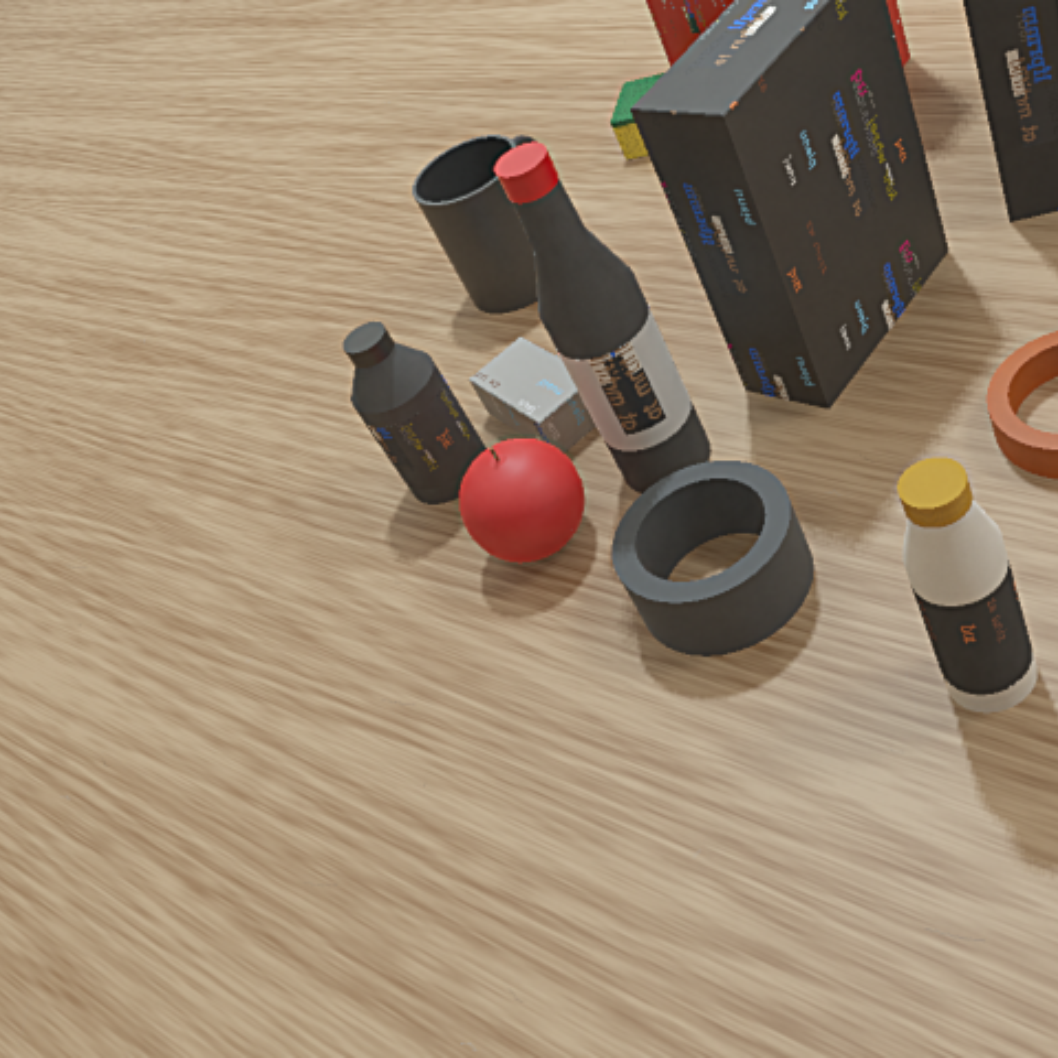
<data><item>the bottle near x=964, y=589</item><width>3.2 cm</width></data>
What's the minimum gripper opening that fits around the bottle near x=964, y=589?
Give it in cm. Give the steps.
Physical size ≈ 3.2 cm, as given
So the width is 3.2 cm.
